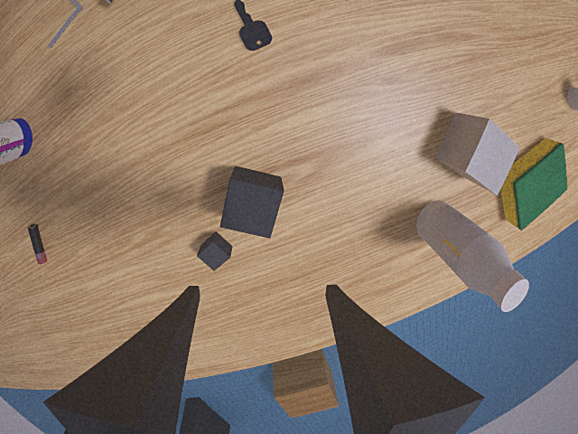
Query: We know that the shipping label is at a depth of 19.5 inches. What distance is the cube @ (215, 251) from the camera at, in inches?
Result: 10.3 inches.
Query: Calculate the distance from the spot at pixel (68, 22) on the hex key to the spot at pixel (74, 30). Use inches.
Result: 0.5 inches.
